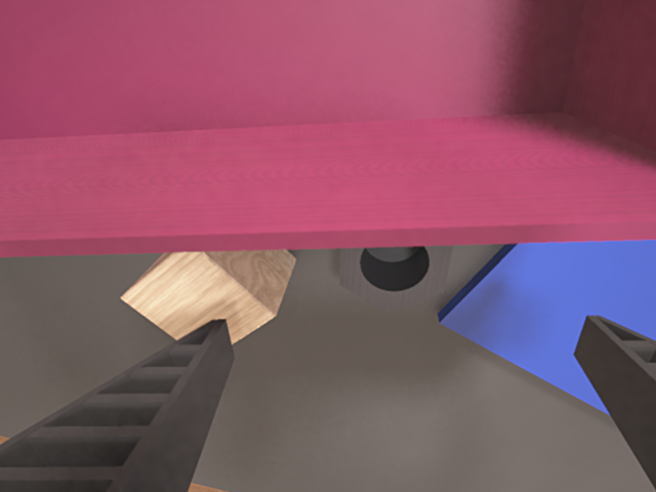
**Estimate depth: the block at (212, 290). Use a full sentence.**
Relative to the camera, the block at (212, 290) sits at a depth of 10.2 cm.

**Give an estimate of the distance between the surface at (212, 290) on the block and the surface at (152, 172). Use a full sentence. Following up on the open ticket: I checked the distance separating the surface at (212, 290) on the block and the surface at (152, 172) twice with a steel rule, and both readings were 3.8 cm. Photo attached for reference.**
The segment joining the surface at (212, 290) on the block and the surface at (152, 172) has a length of 3.8 cm.

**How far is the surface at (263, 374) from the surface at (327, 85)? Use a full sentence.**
The distance from the surface at (263, 374) to the surface at (327, 85) is 12.2 cm.

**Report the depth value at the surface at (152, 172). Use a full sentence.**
The surface at (152, 172) sits 7.5 cm from the camera.

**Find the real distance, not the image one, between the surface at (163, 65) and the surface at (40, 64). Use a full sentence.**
As the crow flies, the surface at (163, 65) to the surface at (40, 64) is 3.4 cm.

